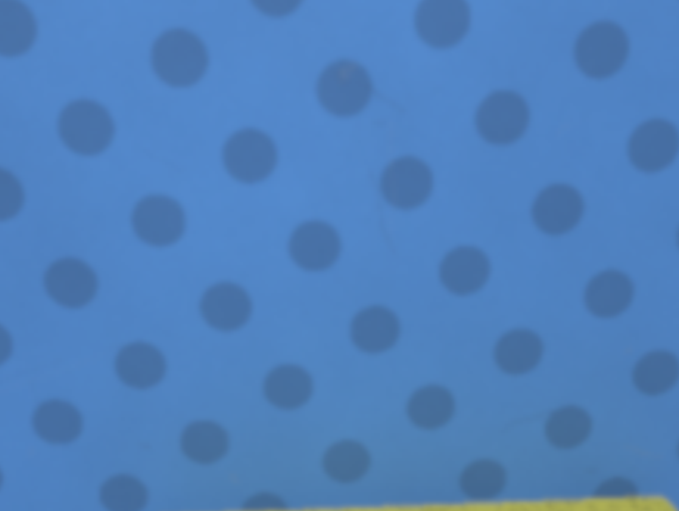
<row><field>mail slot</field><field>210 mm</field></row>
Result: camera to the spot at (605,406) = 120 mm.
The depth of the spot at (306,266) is 110 mm.
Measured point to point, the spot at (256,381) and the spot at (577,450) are 53 mm apart.
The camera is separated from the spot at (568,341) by 116 mm.
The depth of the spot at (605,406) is 120 mm.
